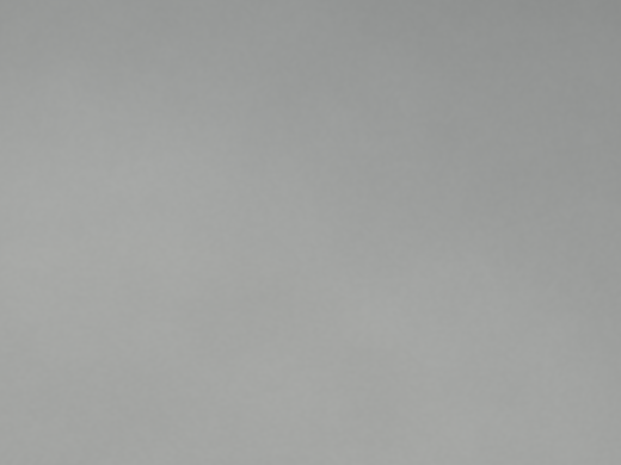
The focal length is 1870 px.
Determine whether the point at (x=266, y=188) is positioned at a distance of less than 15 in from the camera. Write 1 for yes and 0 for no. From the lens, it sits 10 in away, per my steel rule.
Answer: 1
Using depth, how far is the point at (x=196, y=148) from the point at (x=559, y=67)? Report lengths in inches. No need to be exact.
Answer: I get 2 in.
